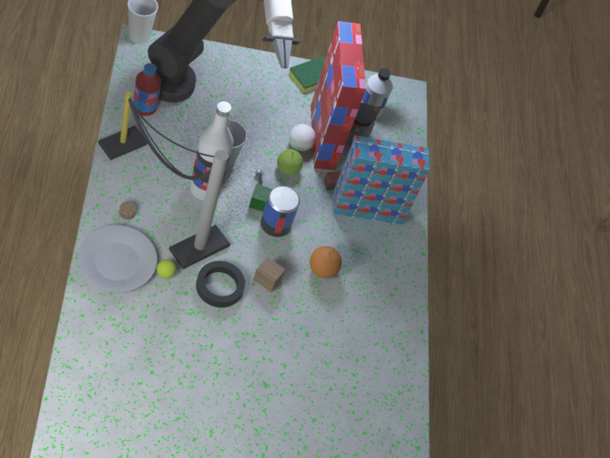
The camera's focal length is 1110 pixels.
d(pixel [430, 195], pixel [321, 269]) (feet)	3.9
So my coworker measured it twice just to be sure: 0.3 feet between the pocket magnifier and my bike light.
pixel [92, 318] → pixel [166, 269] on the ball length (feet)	0.6
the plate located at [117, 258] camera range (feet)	8.1
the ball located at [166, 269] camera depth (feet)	8
